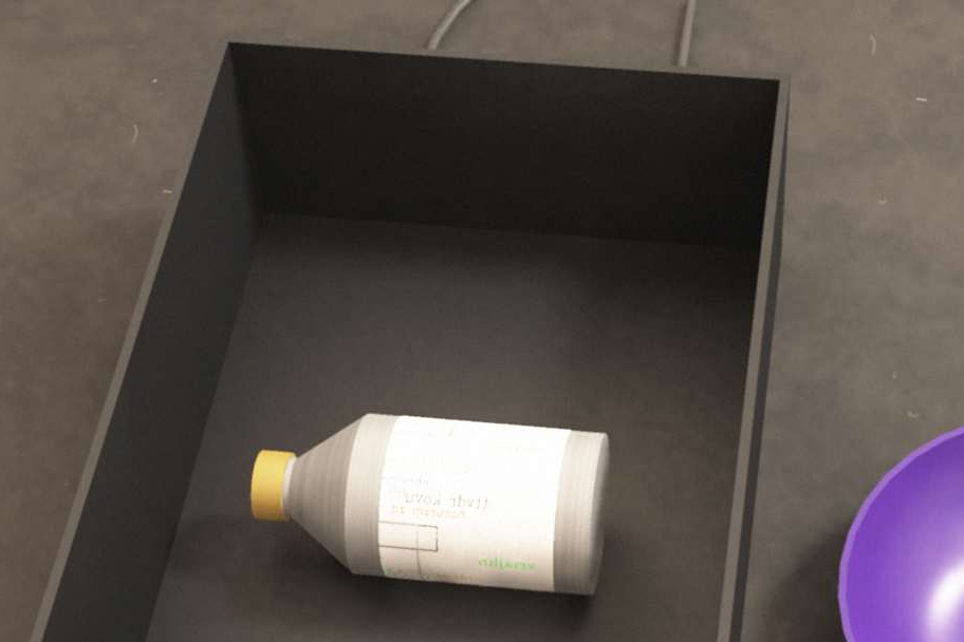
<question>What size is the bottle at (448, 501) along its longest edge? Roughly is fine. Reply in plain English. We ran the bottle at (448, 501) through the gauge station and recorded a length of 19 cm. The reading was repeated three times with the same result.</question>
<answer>It's 19 cm.</answer>
